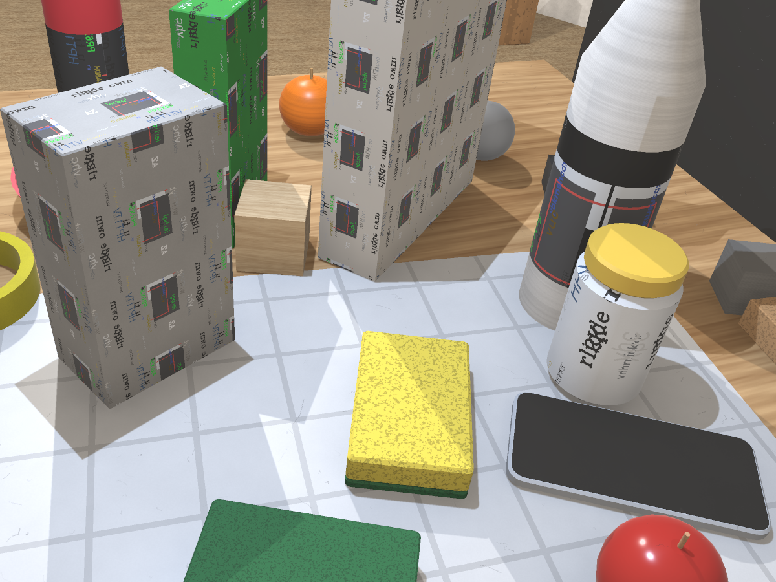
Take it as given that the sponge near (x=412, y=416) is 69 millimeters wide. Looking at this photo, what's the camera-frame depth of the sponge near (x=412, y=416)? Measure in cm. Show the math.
Physical size = 6.9 cm (as stated)
Opposite edges: (353, 408), (471, 421)
Size in pixels = sqrt((471 - 353)^2 + (421 - 408)^2) = 119 px
Focal length: about 760 px
Depth = focal length * physical size / size in pixels = 760 * 6.9 / 119 = 44.1 cm
